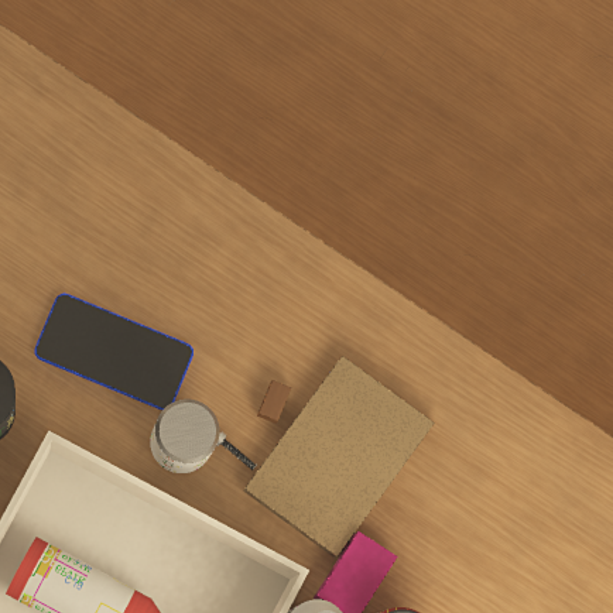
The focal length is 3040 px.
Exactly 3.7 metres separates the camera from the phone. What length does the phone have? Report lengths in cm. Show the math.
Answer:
Depth = 370.0 cm (given)
Opposite edges: (46, 323), (183, 380)
Size in the image = √((183 - 46)² + (380 - 323)²) = 148 px
Physical size = depth · size in the image / focal length = 370.0 · 148 / 3040 = 18.0 cm
